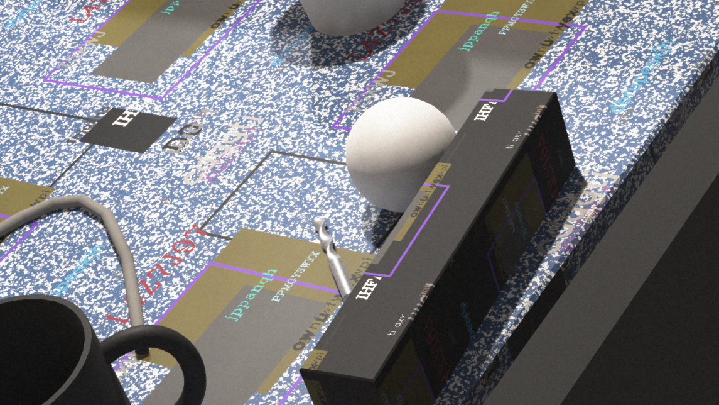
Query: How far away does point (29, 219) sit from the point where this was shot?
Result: around 100.6 cm
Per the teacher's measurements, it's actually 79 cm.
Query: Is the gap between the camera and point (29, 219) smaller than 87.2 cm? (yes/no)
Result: yes
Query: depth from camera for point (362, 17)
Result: around 83 cm
